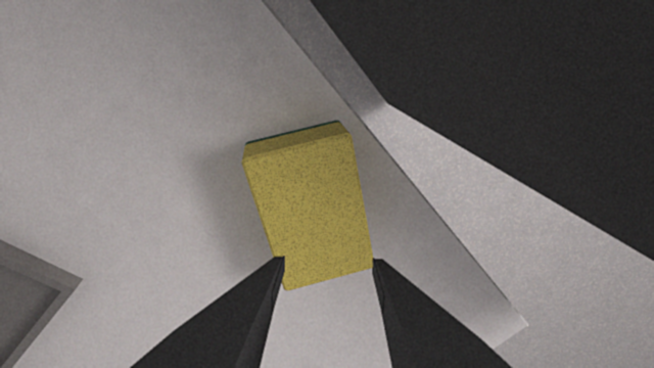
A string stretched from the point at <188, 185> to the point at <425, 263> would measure 0.215 m.
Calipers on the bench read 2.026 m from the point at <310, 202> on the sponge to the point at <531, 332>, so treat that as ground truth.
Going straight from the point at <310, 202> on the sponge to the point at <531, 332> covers 2.026 m.
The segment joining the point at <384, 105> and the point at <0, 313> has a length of 1.075 m.
